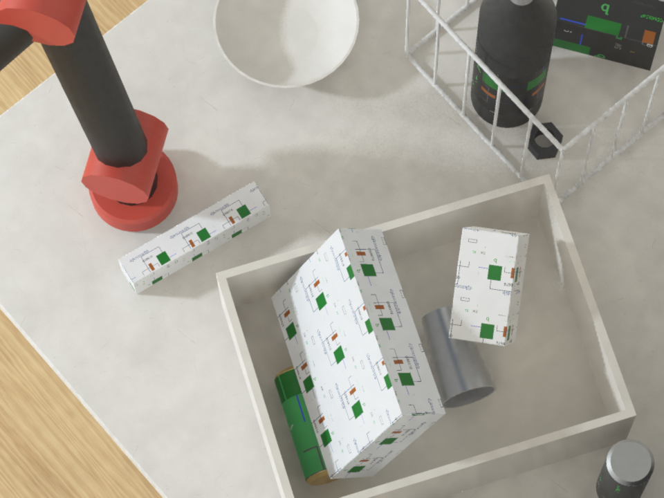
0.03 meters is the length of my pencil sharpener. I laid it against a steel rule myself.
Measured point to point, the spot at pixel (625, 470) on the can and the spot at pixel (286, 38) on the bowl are 0.7 meters apart.
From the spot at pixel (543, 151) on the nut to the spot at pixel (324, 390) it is 0.42 meters.
